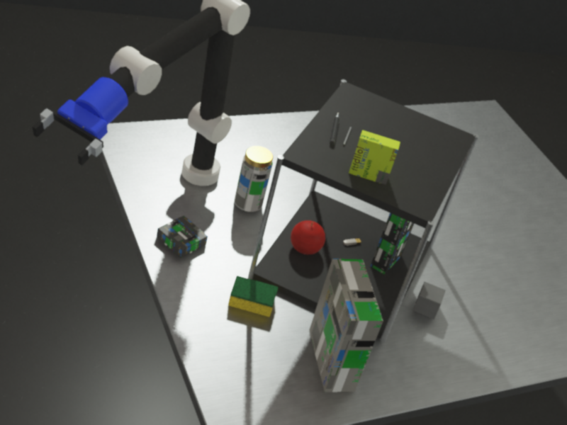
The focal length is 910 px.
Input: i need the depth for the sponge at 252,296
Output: 6.1 feet
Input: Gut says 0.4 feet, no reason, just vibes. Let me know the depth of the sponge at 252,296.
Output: 6.1 feet
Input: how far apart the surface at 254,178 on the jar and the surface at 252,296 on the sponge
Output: 1 foot
